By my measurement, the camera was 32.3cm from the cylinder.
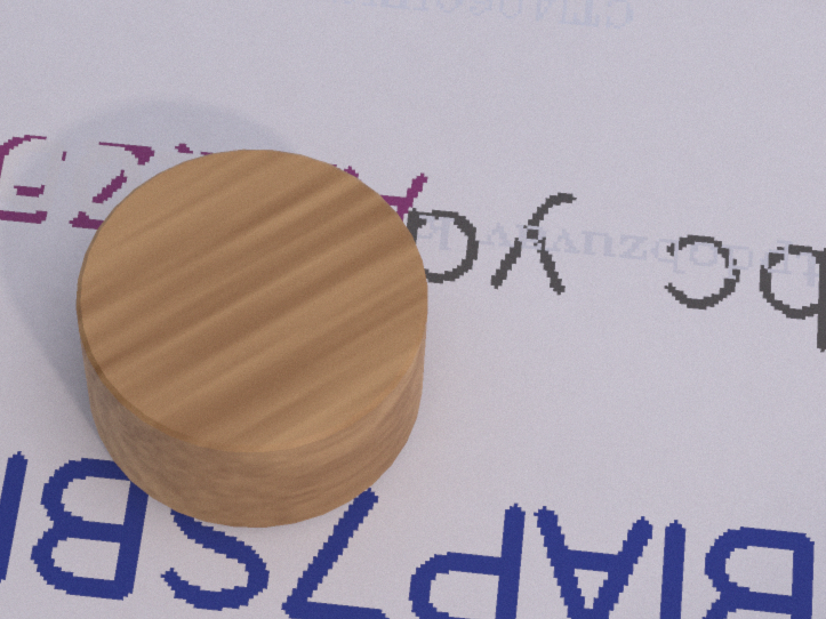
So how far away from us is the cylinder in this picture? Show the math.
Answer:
Distance ≈ 32.3 cm (your figure)
Answer: 32.3 cm
